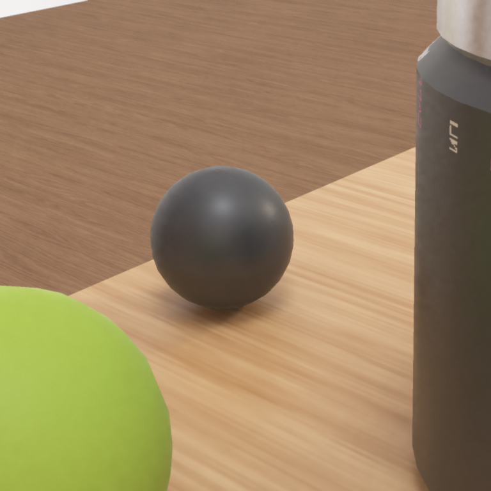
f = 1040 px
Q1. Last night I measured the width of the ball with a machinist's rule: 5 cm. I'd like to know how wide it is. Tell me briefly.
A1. 5 cm

